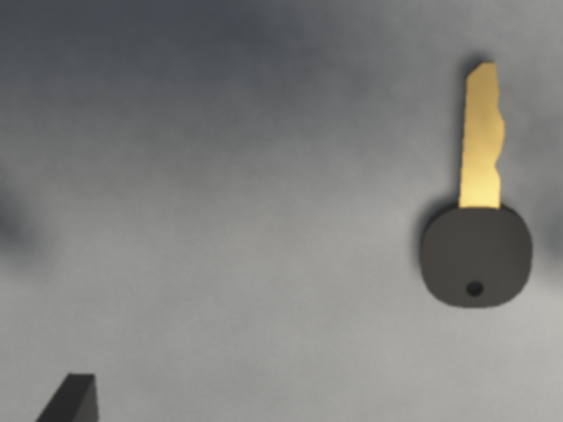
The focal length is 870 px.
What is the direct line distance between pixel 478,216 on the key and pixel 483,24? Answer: 41 mm.
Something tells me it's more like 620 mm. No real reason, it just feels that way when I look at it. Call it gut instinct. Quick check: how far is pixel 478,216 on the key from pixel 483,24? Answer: 41 mm.
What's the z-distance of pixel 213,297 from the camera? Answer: 204 mm.
